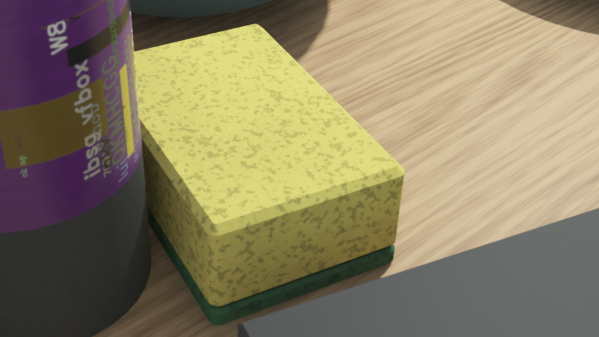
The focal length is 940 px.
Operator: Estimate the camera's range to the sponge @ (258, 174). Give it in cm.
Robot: about 23.9 centimeters
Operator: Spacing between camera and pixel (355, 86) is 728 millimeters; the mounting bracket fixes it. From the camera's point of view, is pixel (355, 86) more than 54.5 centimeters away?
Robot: yep
